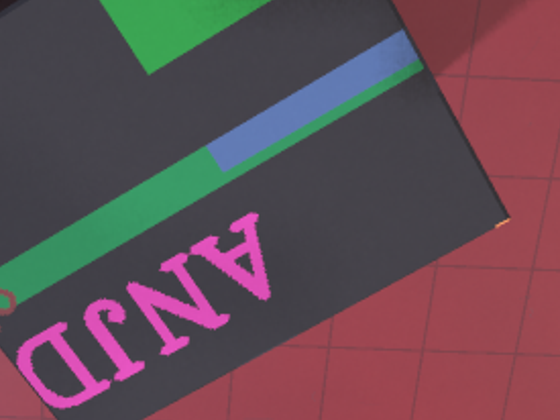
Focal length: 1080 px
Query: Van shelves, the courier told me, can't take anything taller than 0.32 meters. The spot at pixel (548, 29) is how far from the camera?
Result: about 0.26 meters
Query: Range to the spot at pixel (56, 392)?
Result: about 0.197 meters
